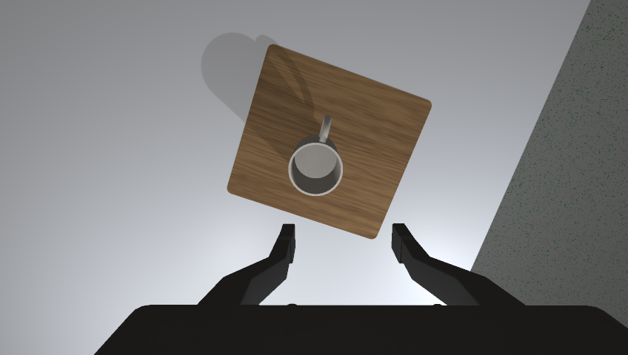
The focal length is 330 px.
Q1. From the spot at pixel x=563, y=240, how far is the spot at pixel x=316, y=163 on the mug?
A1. approximately 1624 mm

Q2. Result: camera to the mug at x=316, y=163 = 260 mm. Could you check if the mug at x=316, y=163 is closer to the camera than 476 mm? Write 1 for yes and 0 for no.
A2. 1

